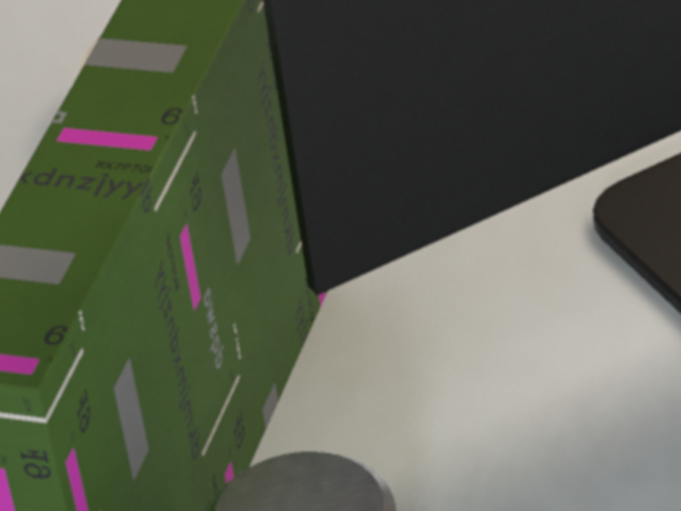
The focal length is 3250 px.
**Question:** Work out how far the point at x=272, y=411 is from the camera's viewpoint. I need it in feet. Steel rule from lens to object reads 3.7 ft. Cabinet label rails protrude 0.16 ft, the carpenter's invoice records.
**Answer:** 3.7 ft.

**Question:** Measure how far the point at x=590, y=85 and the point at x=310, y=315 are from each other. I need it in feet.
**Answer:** 0.5 ft.

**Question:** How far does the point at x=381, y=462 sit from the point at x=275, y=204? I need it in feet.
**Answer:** 0.3 ft.

